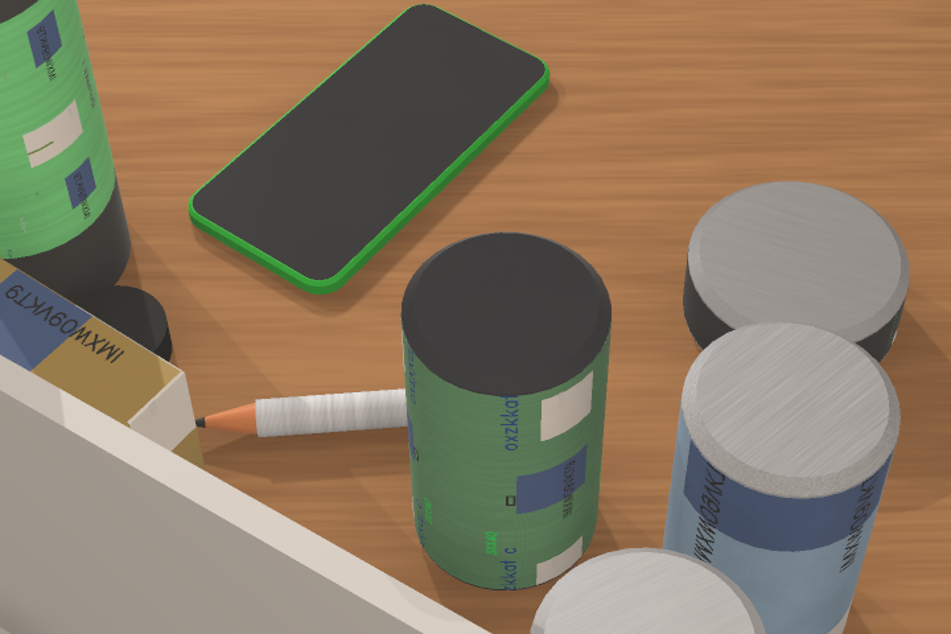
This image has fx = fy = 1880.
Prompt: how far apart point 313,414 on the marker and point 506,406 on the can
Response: 5.5 inches

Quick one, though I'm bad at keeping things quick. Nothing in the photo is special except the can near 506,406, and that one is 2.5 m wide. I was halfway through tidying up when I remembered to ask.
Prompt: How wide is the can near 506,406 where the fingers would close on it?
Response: About 2.5 inches, going by the photo. Is 2.5 m a typo?

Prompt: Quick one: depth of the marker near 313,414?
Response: 27.2 inches

